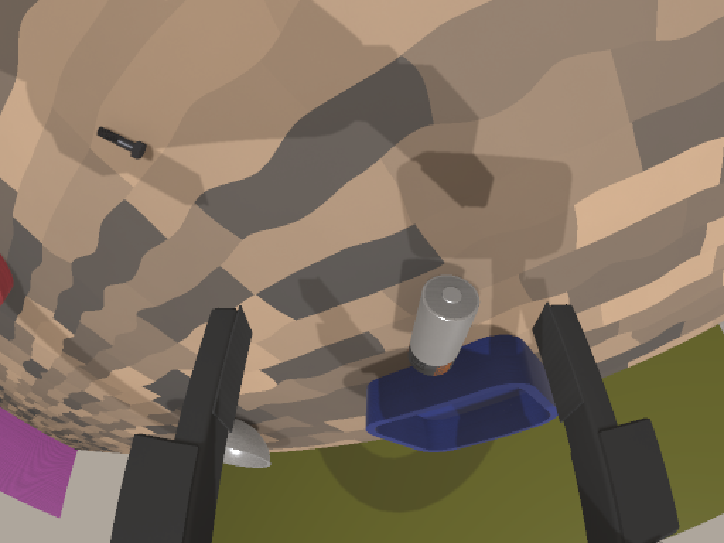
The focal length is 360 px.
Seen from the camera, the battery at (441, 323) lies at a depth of 0.144 meters.
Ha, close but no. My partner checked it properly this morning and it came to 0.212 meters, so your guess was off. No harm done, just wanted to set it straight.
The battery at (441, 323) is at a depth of 0.212 meters.
